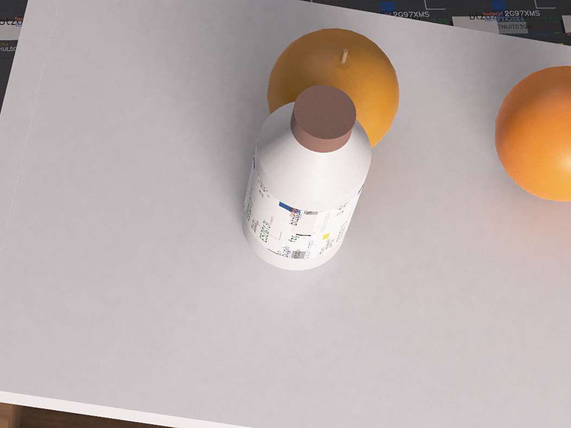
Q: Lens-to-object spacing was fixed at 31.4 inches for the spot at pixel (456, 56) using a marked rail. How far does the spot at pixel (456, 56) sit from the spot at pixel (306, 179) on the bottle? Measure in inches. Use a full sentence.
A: The straight-line distance between the spot at pixel (306, 179) on the bottle and the spot at pixel (456, 56) is 7.4 inches.
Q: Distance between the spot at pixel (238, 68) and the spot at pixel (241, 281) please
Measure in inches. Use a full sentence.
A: The Euclidean distance from the spot at pixel (238, 68) to the spot at pixel (241, 281) measures 5.1 inches.
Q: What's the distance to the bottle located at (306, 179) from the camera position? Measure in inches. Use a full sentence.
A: The camera sees the bottle located at (306, 179) at a depth of 25.6 inches.
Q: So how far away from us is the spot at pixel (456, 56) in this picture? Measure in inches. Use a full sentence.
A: The z-distance from the camera to the spot at pixel (456, 56) is 31.4 inches.
